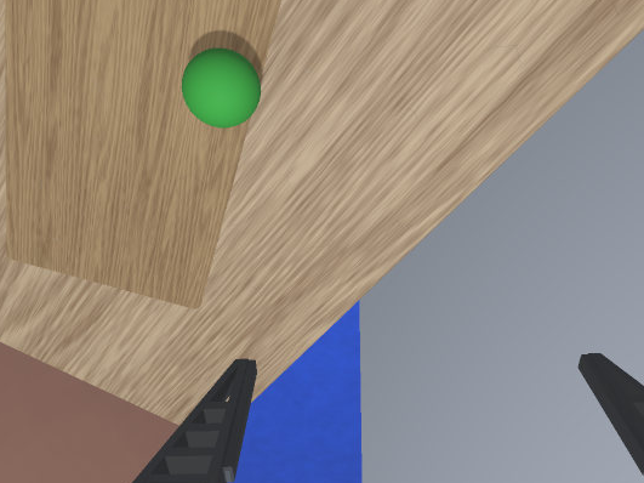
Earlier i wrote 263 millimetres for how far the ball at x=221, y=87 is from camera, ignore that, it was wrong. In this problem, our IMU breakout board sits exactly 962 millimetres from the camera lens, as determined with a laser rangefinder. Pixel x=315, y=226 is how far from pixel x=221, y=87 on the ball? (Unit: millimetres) Around 175 millimetres
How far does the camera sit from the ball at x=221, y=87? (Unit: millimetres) Around 360 millimetres
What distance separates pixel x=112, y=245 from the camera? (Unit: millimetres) Around 514 millimetres
